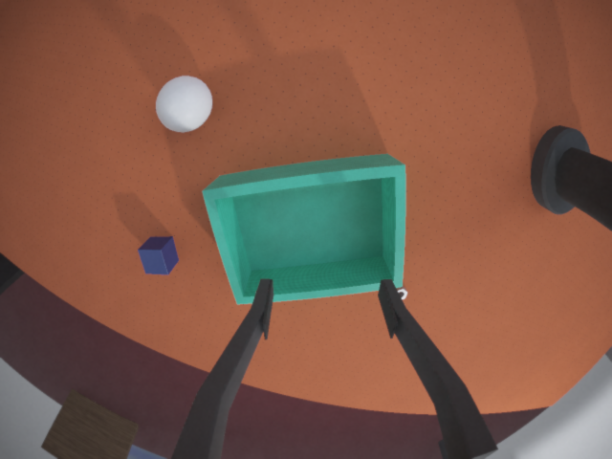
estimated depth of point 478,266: 24.1 centimetres
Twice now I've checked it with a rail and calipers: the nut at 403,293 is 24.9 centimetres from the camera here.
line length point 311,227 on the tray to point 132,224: 16.8 centimetres
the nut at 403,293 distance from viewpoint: 24.9 centimetres
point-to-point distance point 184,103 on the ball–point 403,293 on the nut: 24.2 centimetres
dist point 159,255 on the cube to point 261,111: 14.3 centimetres
